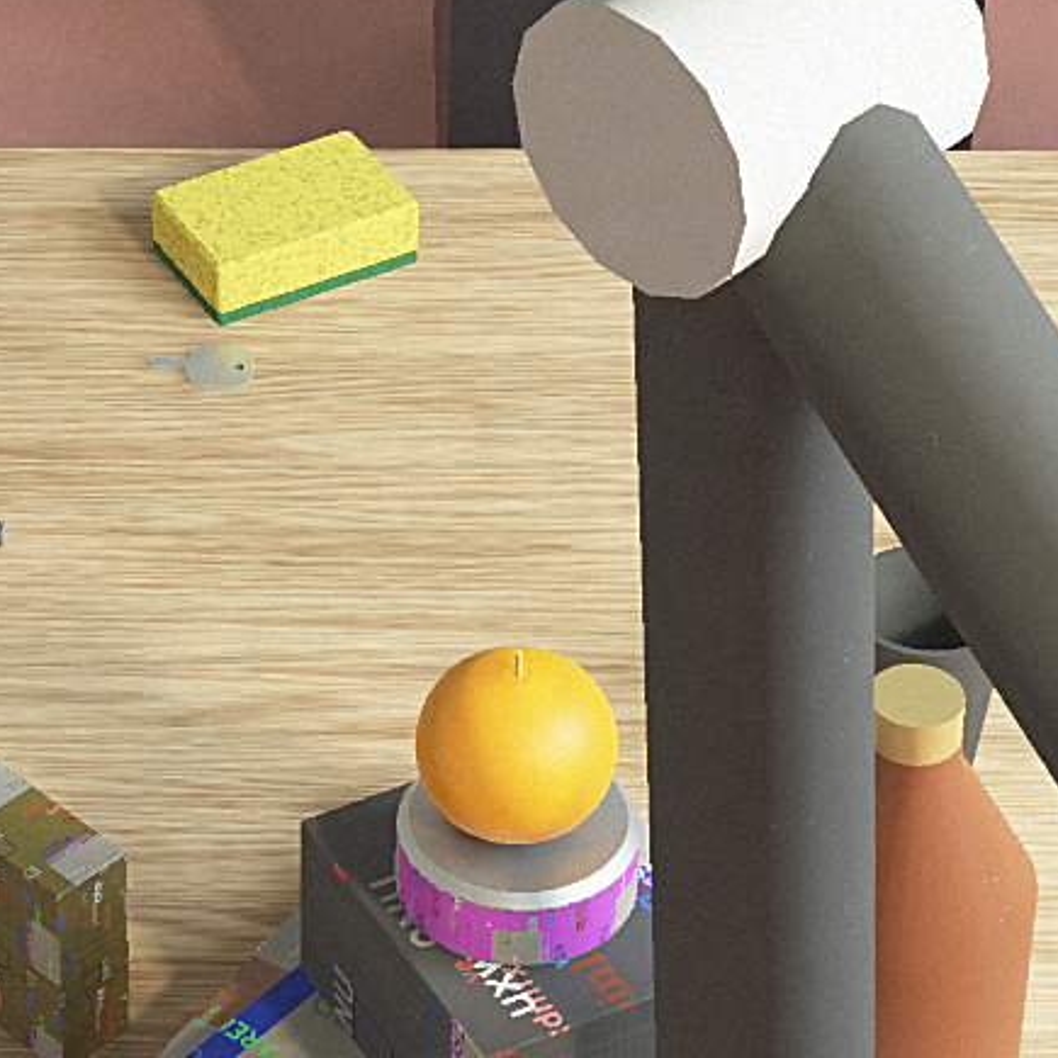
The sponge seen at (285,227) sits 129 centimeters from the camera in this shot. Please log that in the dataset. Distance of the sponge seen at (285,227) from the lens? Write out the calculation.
Depth: about 129.0 cm, as given
So the depth is 129.0 cm.
